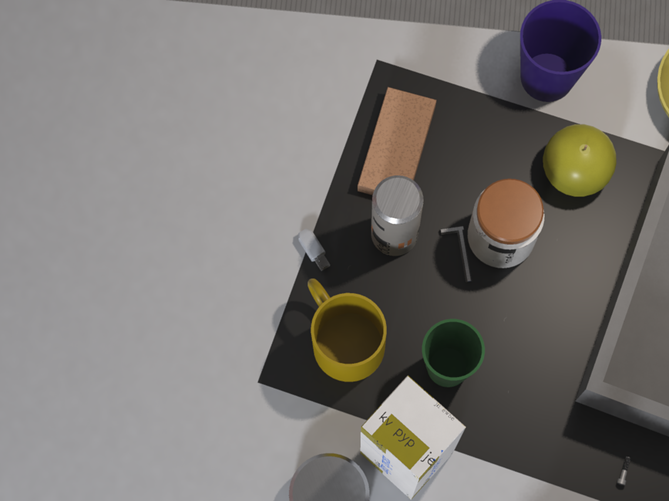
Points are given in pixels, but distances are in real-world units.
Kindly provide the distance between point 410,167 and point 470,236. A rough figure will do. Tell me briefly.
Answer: It's about 0.1 m.
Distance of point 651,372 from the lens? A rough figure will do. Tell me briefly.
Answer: Looks like 1.5 m.
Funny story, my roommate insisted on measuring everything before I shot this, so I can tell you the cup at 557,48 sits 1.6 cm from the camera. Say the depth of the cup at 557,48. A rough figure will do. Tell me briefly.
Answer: 1.6 cm can't be right. It looks like about 1.6 m.
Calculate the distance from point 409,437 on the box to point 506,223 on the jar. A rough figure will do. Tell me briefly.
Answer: Estimated: 0.3 m.
